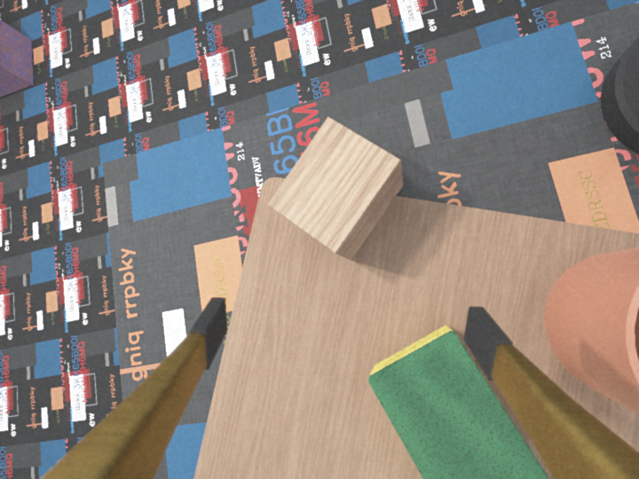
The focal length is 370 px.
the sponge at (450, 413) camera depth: 214 mm
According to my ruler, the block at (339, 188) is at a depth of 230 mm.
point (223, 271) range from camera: 308 mm
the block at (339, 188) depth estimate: 230 mm
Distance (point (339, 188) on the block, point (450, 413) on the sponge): 148 mm
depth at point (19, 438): 1084 mm
